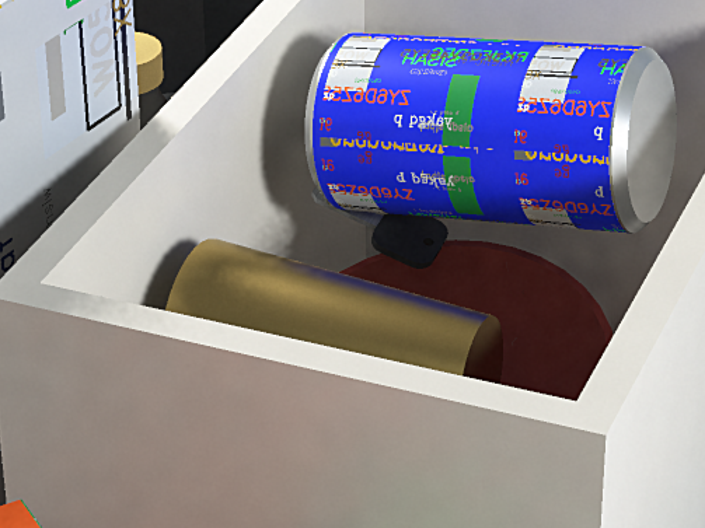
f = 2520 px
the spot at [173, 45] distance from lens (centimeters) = 131.2
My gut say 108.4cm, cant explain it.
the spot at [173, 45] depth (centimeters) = 131.2
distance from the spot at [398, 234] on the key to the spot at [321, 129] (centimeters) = 5.9
